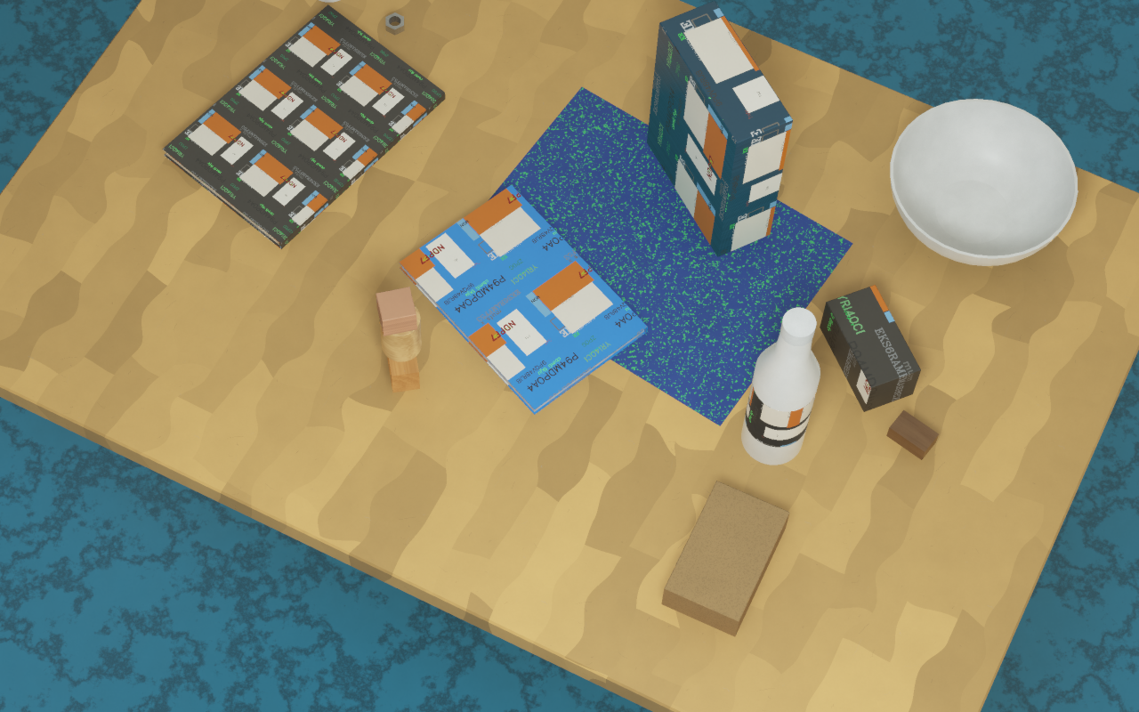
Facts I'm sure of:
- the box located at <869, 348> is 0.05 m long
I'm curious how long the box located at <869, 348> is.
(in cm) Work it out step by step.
Actual size = 5.0 cm (from the question)
There's nothing to calculate: the length is 5.0 cm.
